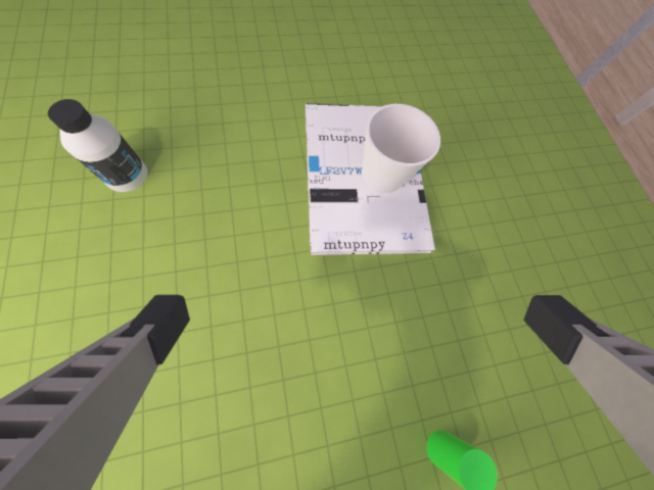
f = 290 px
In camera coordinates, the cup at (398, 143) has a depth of 387 mm.
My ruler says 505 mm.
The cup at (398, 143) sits 505 mm from the camera.
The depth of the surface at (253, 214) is 491 mm.
